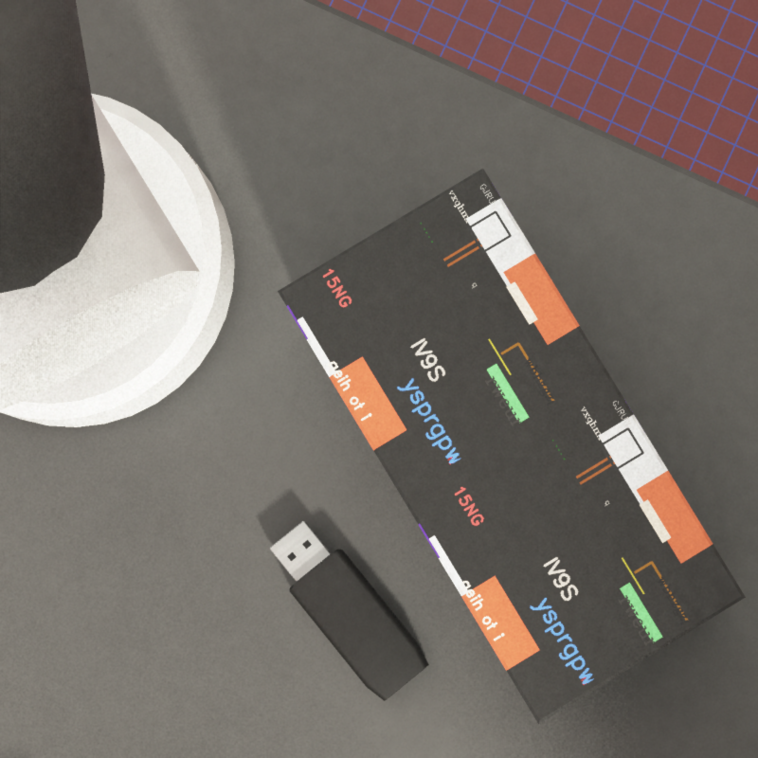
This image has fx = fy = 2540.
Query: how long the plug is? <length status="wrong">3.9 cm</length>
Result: about 5.2 cm
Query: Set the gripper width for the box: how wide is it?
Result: about 5.9 cm
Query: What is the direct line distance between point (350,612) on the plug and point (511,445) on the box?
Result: about 9.3 cm
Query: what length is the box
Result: about 12.3 cm
